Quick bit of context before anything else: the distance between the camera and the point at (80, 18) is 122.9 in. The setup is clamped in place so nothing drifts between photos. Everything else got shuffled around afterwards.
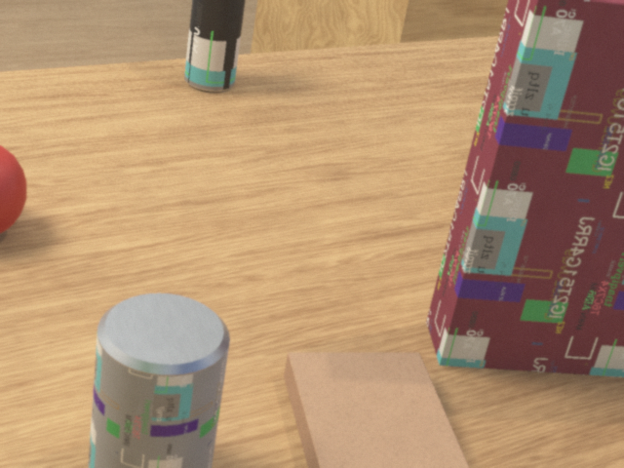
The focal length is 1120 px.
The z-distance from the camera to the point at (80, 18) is 122.9 in.
